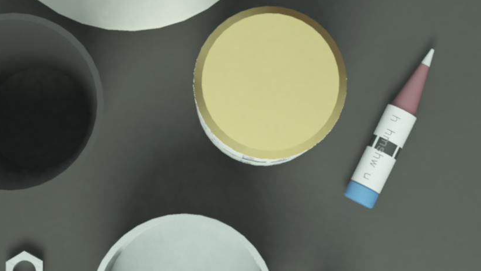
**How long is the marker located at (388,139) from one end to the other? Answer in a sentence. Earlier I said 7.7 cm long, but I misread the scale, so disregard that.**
That's around 9.4 cm.

